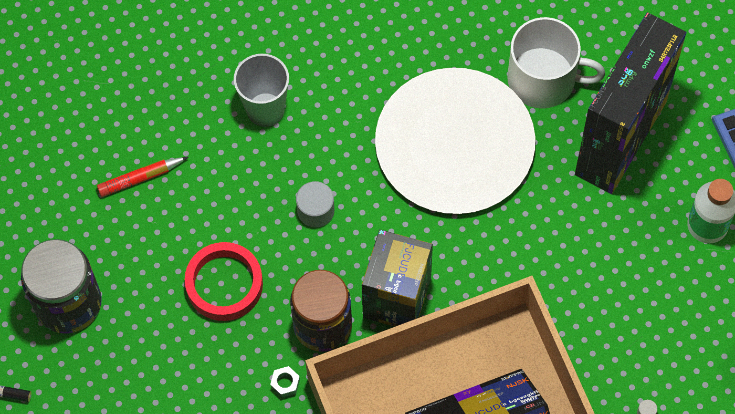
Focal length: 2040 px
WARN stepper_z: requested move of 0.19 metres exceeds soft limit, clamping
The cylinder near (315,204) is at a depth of 2.6 metres.
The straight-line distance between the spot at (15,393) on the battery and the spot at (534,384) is 0.65 metres.
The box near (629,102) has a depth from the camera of 2.47 metres.
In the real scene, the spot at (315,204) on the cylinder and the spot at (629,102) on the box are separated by 0.42 metres, point to point.
